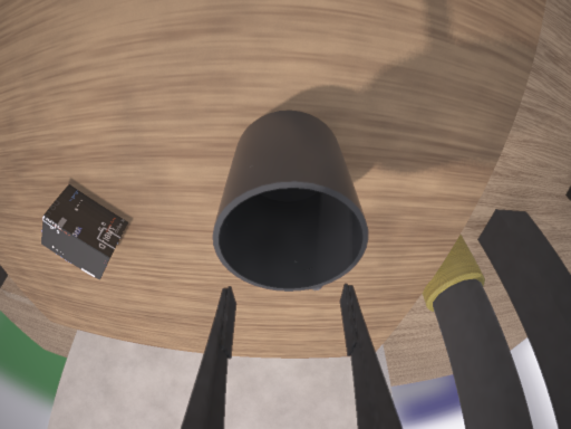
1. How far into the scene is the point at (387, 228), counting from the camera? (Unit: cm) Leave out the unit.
25.6
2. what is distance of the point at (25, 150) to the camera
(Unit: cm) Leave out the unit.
18.6
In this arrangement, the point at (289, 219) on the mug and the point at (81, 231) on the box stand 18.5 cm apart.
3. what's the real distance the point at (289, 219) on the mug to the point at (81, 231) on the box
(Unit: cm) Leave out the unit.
18.5
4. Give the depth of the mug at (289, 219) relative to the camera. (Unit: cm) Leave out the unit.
21.2
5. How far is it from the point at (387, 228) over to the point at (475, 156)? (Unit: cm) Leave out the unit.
10.8
